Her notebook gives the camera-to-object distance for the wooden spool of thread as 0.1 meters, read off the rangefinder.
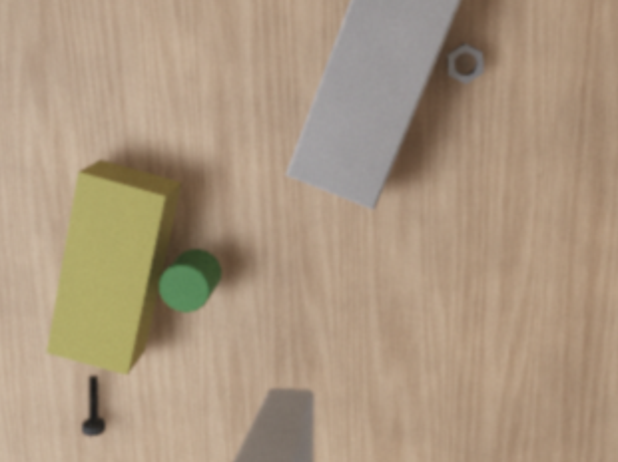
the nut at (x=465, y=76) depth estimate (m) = 0.36
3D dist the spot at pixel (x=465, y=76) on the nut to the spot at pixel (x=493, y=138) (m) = 0.04
